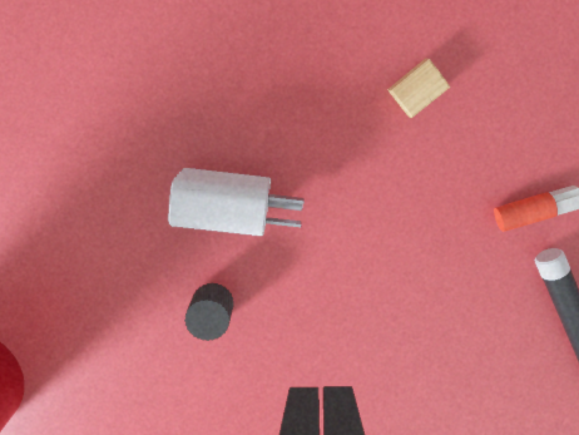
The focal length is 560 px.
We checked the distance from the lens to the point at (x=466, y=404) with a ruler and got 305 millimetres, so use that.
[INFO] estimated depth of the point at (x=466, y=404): 305 millimetres
